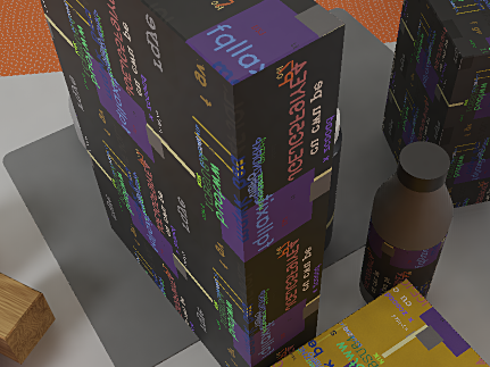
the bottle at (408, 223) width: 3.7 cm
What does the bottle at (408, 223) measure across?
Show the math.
True span ≈ 3.7 cm (from the question)
There's nothing to calculate: the width is 3.7 cm.
